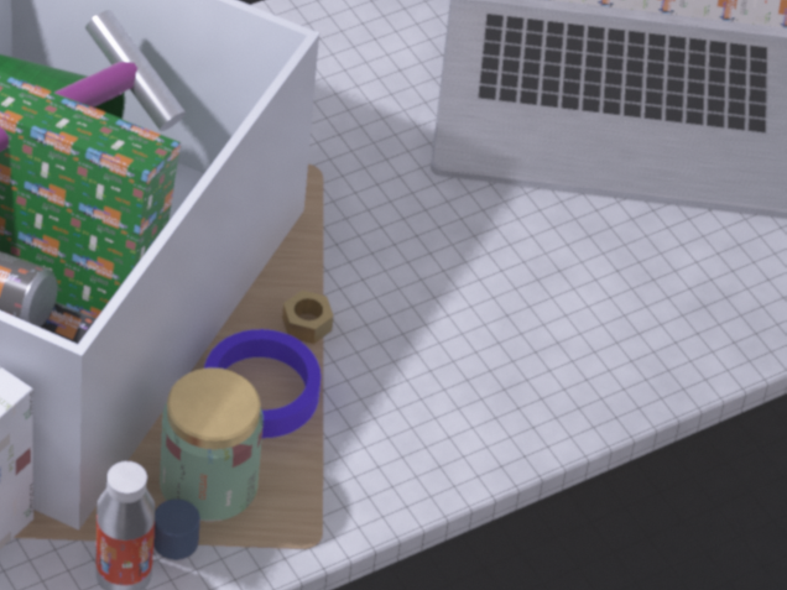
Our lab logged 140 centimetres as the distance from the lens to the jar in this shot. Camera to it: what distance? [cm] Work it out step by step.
Distance ≈ 140.0 cm (your figure)
Answer: 140.0 cm
